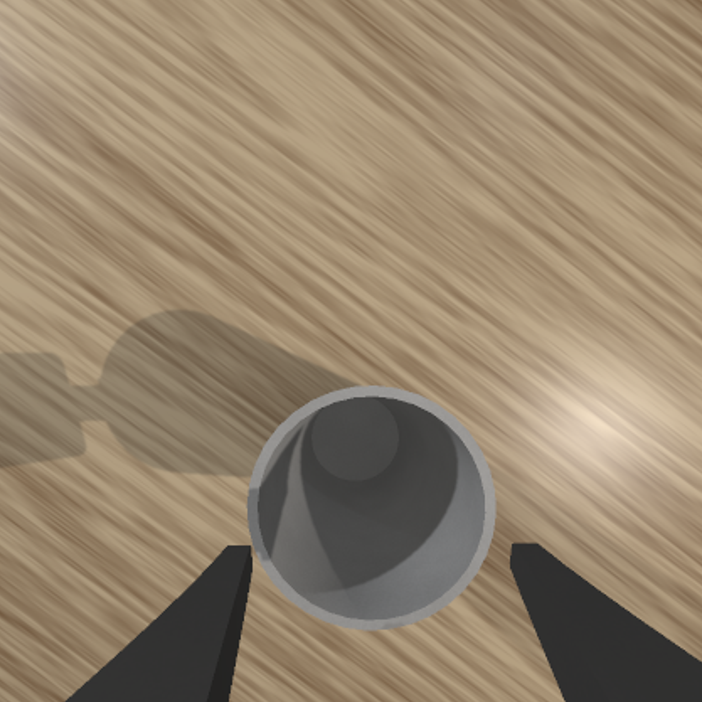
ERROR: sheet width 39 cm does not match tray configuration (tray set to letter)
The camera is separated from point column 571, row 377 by 25.4 cm.
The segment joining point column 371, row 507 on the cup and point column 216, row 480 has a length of 8.4 cm.
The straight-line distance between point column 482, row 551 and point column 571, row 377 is 14 cm.
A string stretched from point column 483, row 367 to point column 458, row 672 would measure 15.6 cm.
